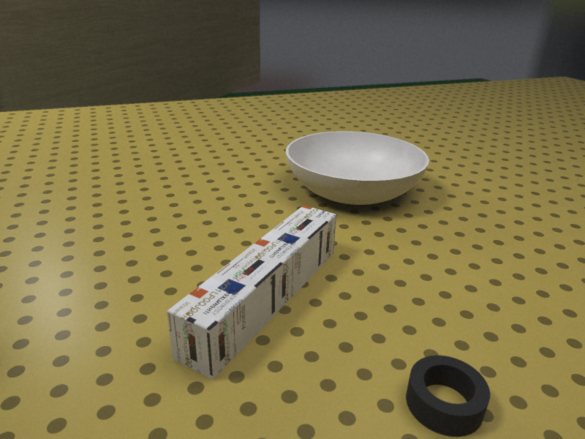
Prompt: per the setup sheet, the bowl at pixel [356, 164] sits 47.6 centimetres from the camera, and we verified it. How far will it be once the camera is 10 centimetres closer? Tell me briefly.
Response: Going by the figure you gave, it's 37.6 centimetres.

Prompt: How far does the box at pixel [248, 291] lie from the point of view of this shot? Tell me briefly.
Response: That's 24.4 centimetres.

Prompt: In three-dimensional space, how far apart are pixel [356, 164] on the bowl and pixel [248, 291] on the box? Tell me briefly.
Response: 26.6 centimetres

